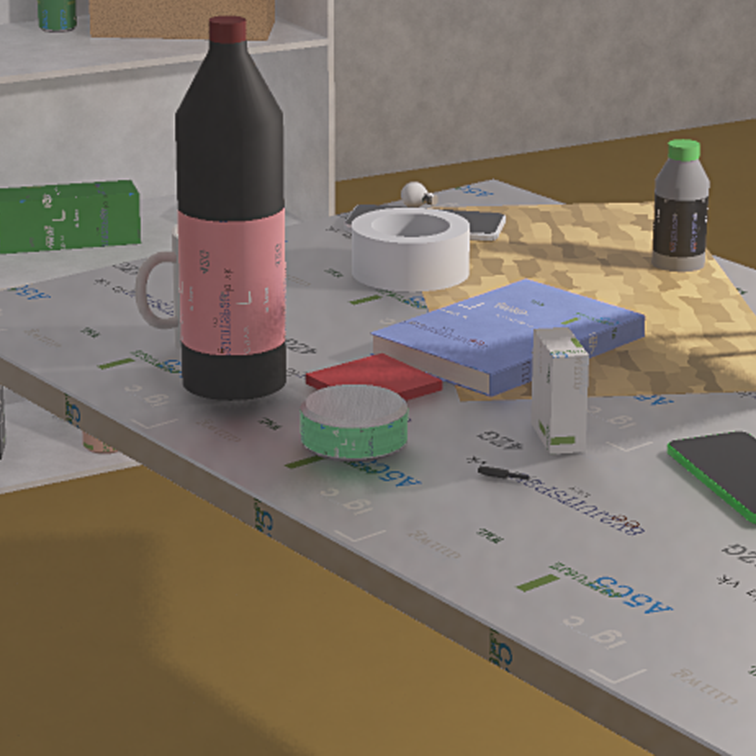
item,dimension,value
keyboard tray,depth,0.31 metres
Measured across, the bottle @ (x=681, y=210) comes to 0.05 metres.
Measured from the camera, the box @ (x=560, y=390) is 1.86 metres away.
